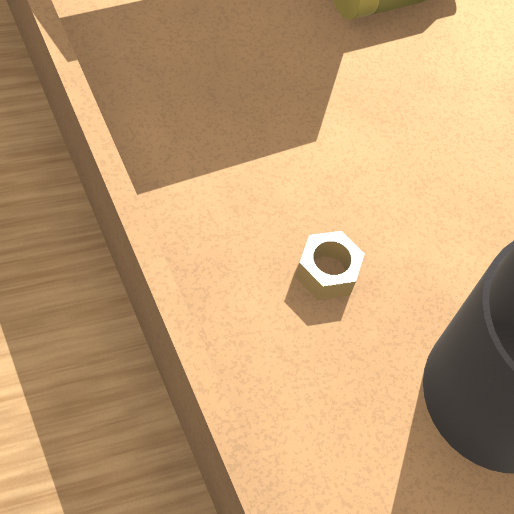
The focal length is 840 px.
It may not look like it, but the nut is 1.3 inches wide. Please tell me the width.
1.3 inches.
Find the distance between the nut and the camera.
18.9 inches.
